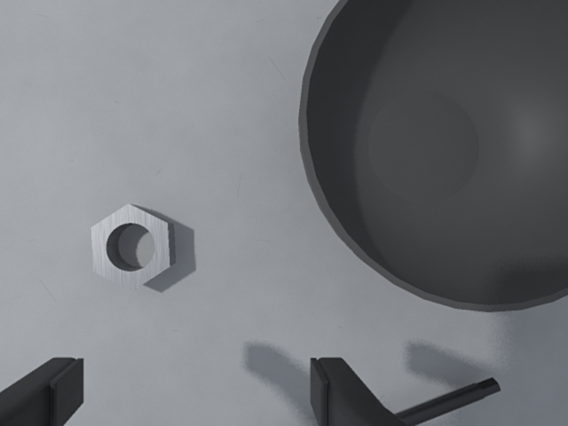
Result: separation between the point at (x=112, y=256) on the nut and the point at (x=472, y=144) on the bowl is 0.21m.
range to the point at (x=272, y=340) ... 0.21m.
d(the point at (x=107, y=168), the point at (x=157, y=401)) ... 0.13m.
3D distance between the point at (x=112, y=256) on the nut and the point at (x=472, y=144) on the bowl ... 0.21m.
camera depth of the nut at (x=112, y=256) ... 0.19m.
